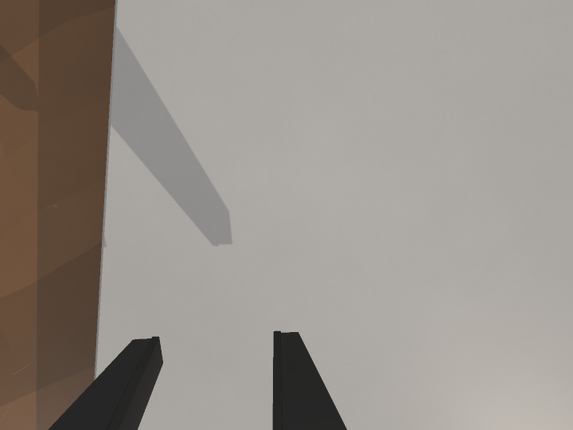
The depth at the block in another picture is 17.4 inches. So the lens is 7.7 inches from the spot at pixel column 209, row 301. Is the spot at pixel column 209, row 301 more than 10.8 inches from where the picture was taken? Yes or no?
no
